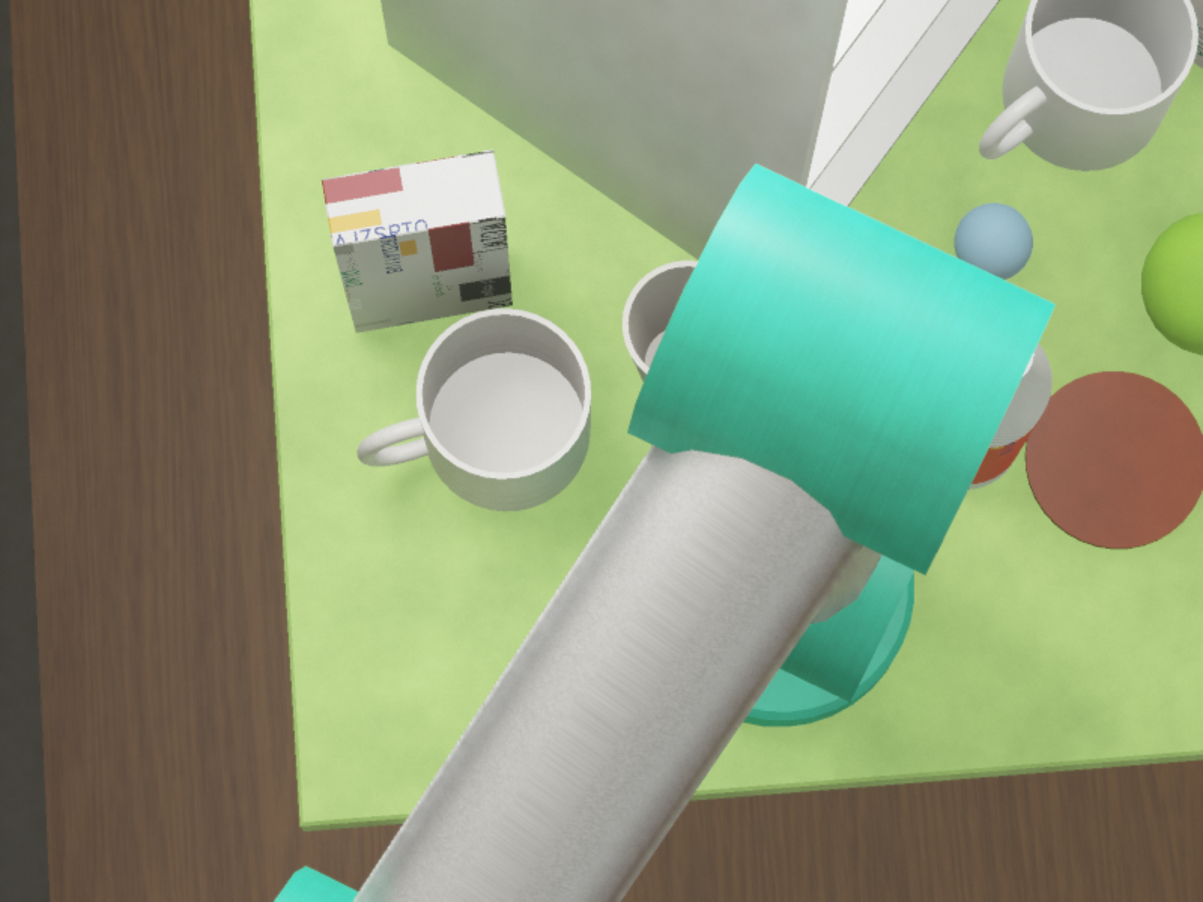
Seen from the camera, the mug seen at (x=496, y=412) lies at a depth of 1.83 m.
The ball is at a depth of 1.81 m.
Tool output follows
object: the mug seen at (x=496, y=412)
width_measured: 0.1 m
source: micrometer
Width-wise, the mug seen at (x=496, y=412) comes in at 0.1 m.
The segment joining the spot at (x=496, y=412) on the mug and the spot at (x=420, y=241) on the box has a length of 0.17 m.
